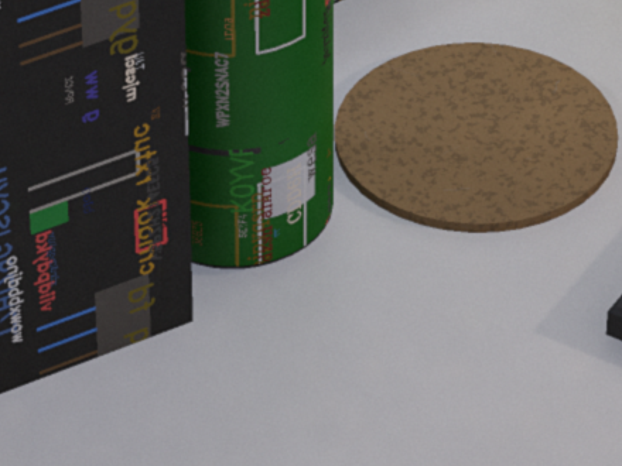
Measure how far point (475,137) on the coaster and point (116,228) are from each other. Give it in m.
approx. 0.16 m
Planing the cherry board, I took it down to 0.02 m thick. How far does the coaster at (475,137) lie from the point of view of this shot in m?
approx. 1.42 m
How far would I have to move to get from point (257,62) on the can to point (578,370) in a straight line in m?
approx. 0.14 m
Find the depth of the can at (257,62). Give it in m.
approx. 1.32 m
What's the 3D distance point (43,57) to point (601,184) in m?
approx. 0.24 m
